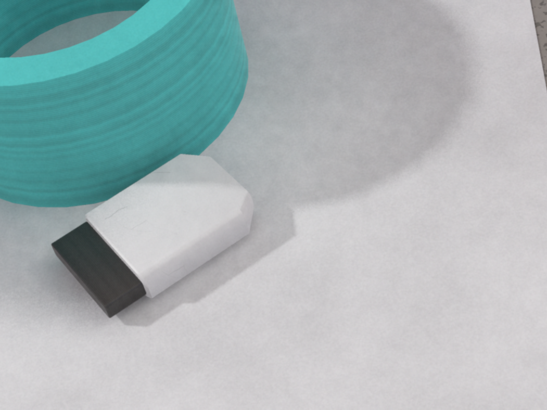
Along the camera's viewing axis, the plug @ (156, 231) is 0.339 m out.
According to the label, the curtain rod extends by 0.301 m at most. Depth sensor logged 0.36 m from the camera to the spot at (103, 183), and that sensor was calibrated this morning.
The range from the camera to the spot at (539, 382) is 0.3 m.
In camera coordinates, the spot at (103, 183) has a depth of 0.36 m.
